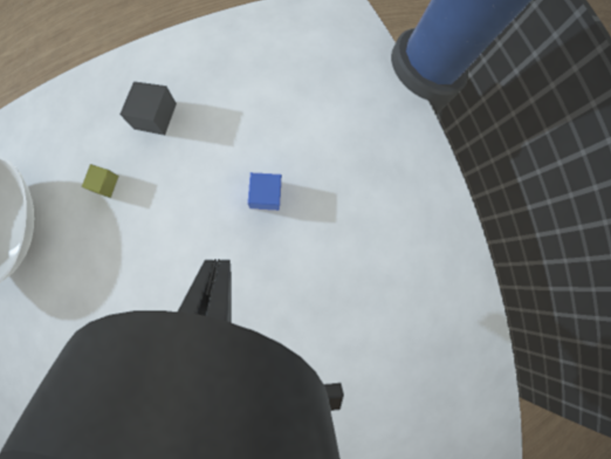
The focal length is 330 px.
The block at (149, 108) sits 0.247m from the camera.
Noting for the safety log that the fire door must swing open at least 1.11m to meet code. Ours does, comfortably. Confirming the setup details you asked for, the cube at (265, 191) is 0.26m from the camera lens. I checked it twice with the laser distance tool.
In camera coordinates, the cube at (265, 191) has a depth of 0.26m.
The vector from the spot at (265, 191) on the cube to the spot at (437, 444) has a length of 0.314m.
